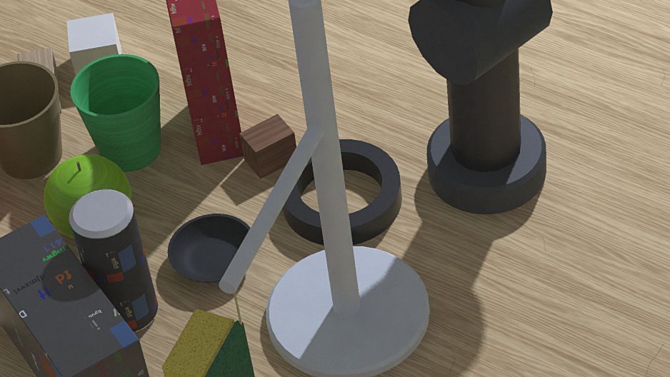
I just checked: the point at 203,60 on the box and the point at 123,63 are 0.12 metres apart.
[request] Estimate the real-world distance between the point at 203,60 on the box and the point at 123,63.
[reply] 0.12 metres
